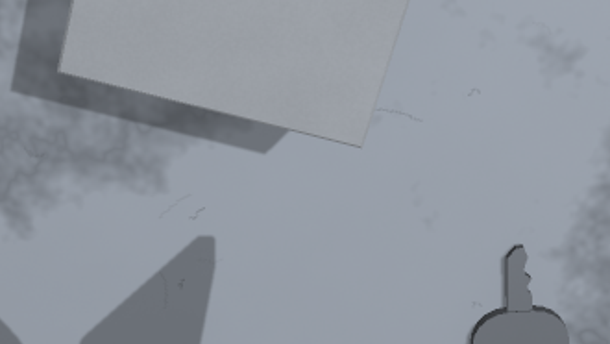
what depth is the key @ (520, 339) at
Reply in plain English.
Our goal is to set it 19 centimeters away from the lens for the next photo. 29.1 centimeters, roughly.
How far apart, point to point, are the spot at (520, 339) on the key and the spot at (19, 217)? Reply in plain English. Close to 14.1 centimeters.
